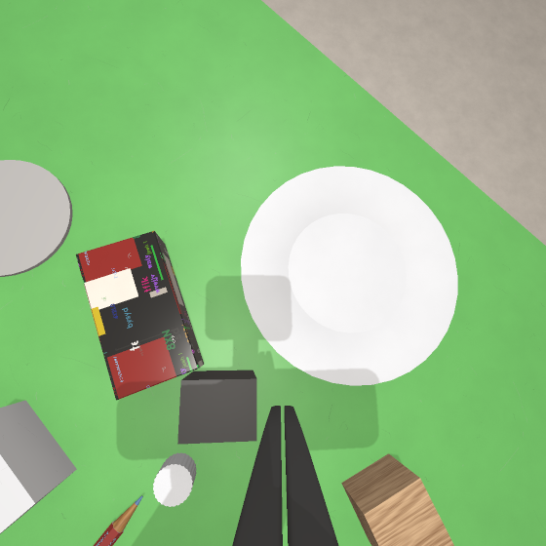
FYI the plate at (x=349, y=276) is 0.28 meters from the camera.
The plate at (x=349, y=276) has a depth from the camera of 0.28 meters.
